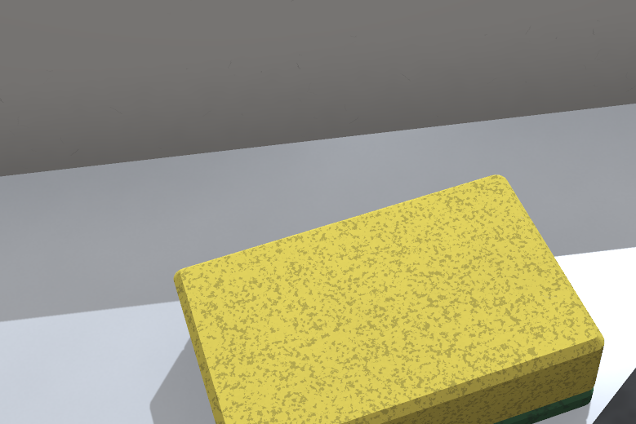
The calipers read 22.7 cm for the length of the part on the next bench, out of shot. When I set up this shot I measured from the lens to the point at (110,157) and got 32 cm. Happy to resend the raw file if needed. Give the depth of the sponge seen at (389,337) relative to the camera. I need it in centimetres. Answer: ~23.9 cm.
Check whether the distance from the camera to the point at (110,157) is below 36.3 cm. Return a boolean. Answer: True
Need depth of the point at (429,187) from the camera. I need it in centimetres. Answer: ~30.5 cm.
